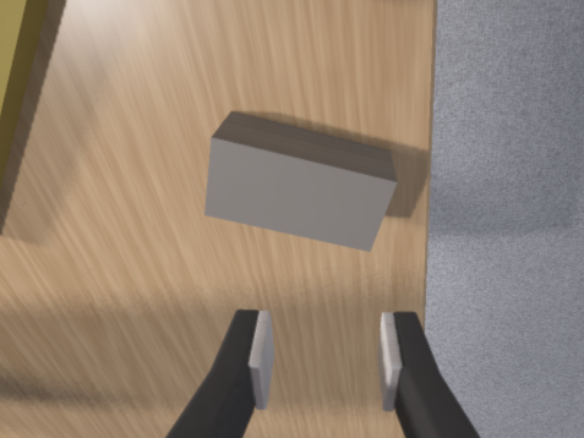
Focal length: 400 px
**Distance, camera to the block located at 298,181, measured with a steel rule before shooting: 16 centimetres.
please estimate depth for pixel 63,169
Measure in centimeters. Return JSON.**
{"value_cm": 20.8}

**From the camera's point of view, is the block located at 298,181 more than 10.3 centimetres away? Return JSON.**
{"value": true}

